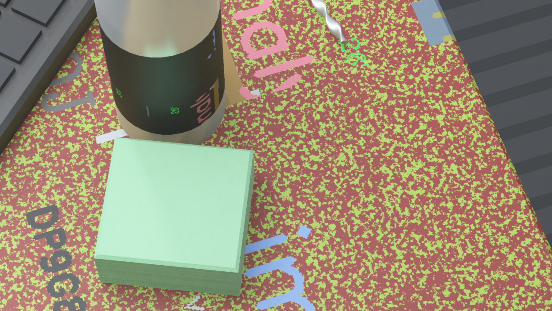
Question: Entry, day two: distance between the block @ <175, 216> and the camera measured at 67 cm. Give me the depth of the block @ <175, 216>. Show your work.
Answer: Depth ≈ 67.0 cm, as given
No estimate is needed, so the answer is 67.0 cm.
